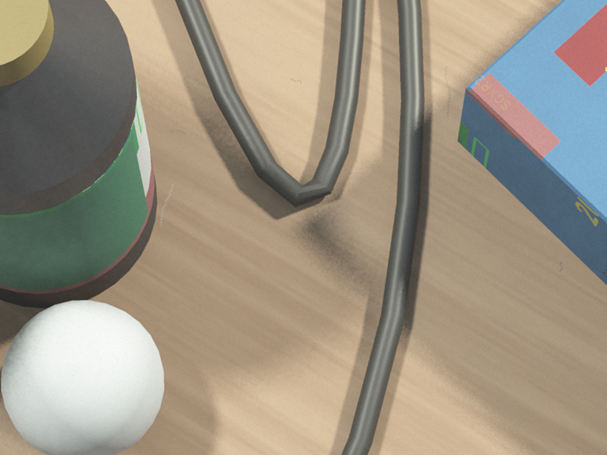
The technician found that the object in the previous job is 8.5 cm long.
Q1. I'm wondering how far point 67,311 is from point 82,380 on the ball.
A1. My estimate is 2.2 cm.

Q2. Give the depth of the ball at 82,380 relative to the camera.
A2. That's 66.6 cm.

